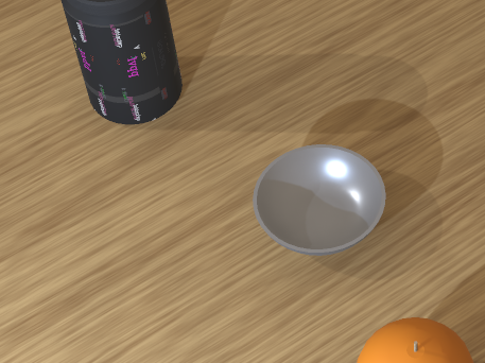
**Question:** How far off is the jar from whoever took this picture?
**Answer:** 105.9 centimetres

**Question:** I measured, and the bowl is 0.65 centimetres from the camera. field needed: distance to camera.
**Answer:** I think there's been a mix-up: it looks like 110.5 centimetres, not 0.65 centimetres.

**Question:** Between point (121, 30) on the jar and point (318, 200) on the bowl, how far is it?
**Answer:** 20.2 centimetres

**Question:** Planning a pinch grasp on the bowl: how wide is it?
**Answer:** 9.6 centimetres

